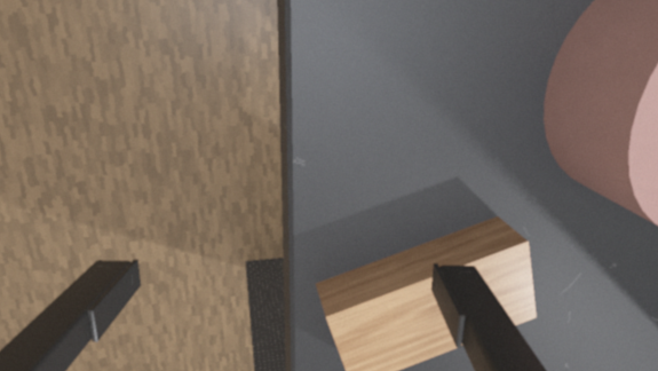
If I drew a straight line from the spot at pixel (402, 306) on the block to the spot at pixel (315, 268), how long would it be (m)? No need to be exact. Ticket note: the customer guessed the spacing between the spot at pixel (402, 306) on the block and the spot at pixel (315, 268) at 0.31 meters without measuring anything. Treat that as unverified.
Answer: 0.04 meters
